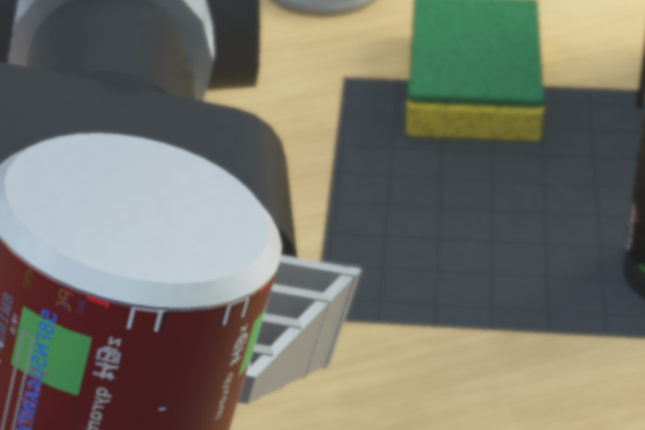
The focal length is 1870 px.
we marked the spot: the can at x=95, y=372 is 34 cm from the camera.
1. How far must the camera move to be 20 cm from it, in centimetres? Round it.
14 cm.
